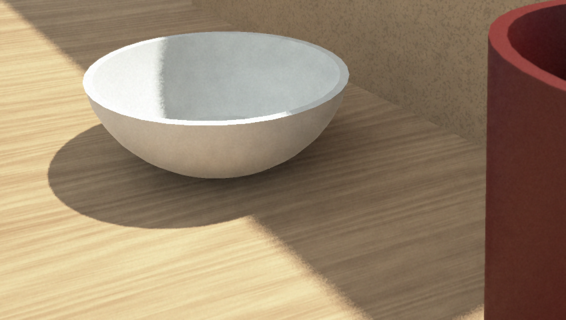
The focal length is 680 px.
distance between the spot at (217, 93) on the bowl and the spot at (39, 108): 7.6 cm
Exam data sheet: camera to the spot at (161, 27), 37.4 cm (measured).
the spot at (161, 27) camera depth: 37.4 cm
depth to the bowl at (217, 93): 26.3 cm
